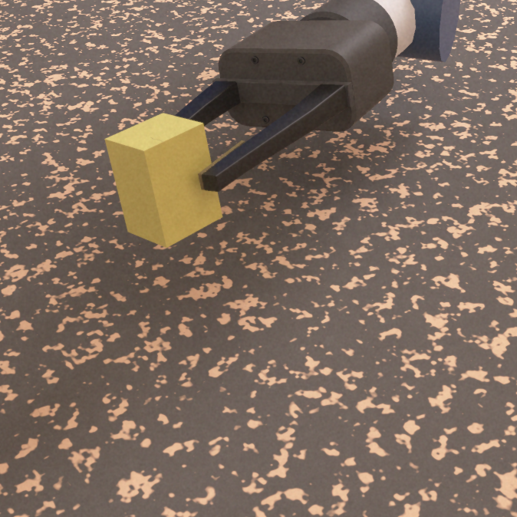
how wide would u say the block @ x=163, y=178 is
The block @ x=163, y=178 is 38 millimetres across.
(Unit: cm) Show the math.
Real span = 3.8 cm, as given
No estimate is needed, so the answer is 3.8 cm.
